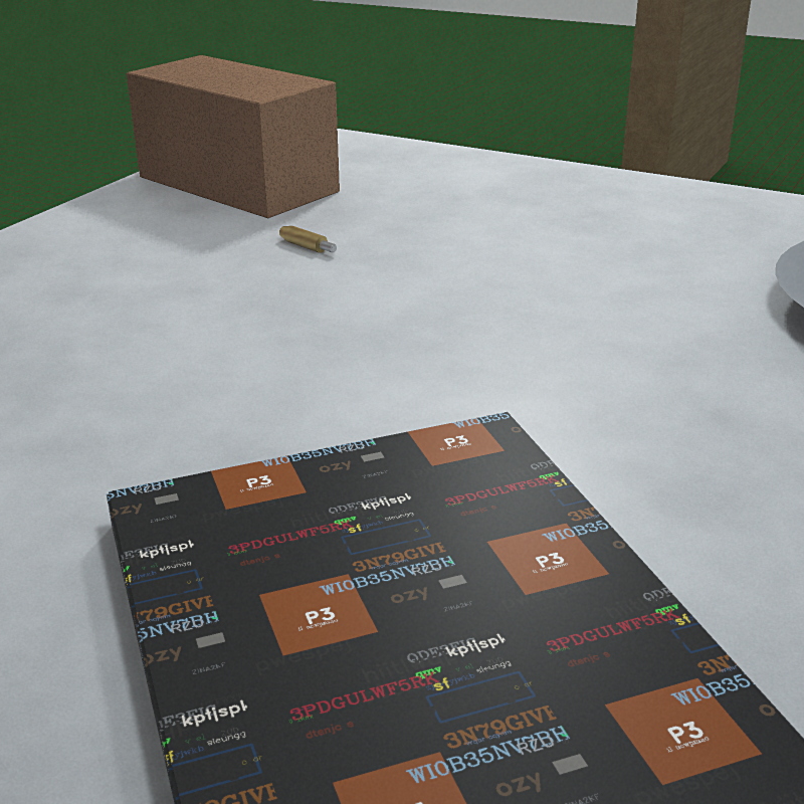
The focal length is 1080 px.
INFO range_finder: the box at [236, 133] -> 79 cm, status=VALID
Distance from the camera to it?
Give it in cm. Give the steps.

Distance ≈ 79.0 cm (given)
No estimate is needed, so the answer is 79.0 cm.
